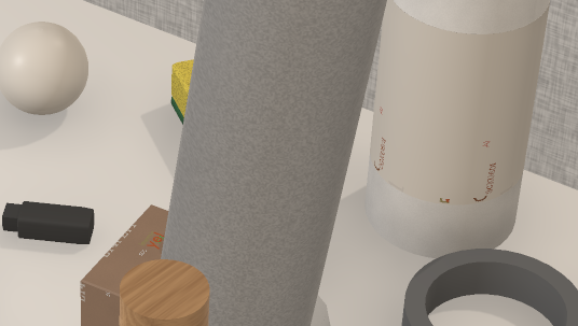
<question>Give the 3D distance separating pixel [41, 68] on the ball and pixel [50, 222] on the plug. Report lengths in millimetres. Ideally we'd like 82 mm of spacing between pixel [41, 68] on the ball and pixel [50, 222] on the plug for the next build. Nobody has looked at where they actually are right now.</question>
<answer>Roughly 111 mm in a straight line.</answer>
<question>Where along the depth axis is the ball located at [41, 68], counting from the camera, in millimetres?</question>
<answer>Depth: 1210 mm.</answer>
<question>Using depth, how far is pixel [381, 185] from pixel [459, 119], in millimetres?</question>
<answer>It's about 78 mm.</answer>
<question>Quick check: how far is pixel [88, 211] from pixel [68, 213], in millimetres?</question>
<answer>Around 12 mm.</answer>
